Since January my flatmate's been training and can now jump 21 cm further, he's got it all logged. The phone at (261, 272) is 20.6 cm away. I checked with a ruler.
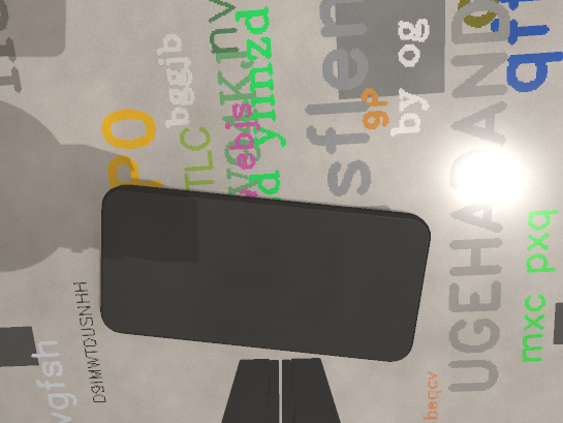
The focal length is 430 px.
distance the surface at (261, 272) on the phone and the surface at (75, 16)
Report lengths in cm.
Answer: 14.4
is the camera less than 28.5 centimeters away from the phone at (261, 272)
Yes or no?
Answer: Yes
